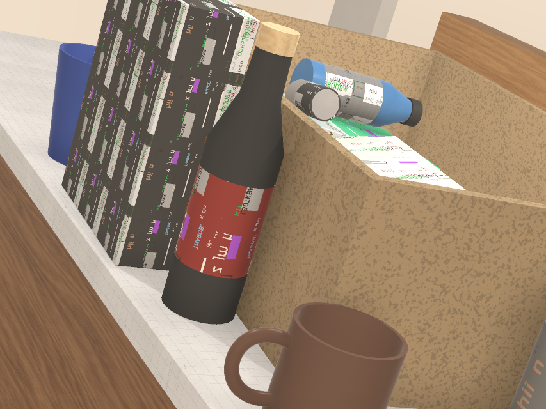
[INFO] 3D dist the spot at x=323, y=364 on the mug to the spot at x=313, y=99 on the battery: 442mm
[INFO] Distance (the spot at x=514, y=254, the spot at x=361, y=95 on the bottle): 418mm
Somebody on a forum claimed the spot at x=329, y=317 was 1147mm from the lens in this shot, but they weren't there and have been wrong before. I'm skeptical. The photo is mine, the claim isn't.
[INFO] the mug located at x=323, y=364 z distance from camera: 729mm
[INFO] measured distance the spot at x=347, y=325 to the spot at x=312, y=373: 74mm
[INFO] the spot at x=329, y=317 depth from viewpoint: 796mm
